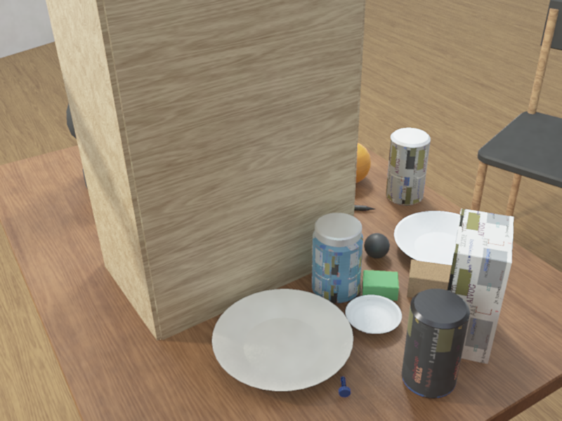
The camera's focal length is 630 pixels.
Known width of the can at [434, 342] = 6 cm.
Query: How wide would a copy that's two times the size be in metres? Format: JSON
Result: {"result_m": 0.12}
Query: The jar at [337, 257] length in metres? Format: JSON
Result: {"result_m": 0.12}
